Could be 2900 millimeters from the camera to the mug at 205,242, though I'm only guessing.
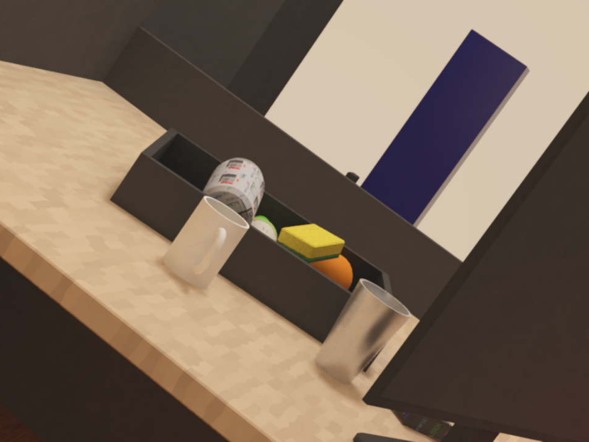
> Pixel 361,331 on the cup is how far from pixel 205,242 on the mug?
The distance is about 213 millimeters.
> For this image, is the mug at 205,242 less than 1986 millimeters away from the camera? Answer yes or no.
Yes.
